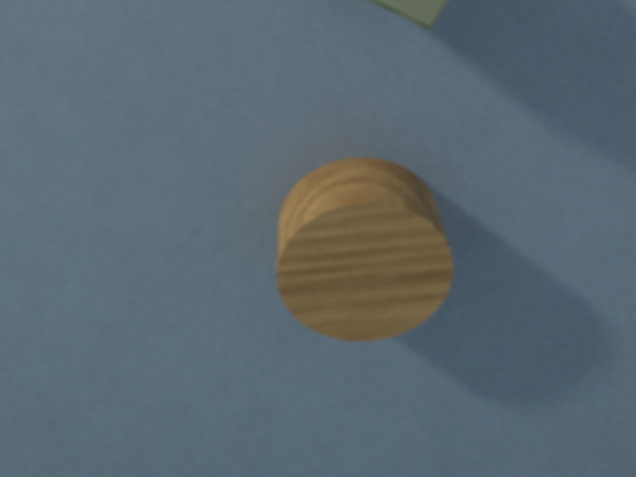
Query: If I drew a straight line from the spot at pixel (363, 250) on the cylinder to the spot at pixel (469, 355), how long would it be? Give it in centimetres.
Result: approximately 9cm
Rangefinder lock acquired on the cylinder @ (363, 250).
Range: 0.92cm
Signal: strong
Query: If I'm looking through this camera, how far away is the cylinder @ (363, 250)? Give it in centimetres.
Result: I think there's been a mix-up: it looks like 22.4cm, not 0.92cm.
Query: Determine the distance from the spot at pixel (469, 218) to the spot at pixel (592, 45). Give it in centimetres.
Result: approximately 6.7cm
